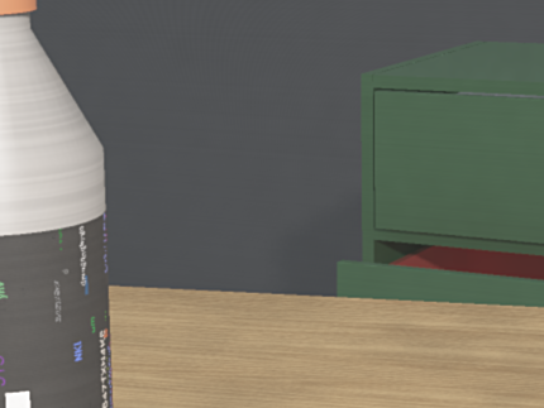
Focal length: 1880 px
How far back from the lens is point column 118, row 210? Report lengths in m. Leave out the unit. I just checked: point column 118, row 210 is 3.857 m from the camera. 3.857
